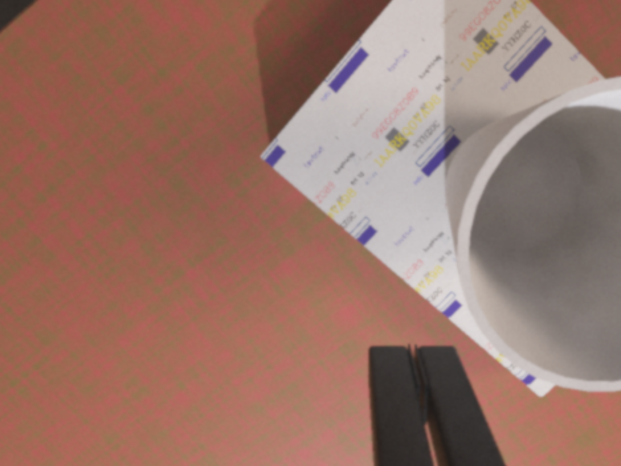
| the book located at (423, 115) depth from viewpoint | 20.1 centimetres |
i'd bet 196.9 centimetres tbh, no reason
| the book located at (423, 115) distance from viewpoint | 20.1 centimetres |
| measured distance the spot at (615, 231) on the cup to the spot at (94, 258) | 23.8 centimetres |
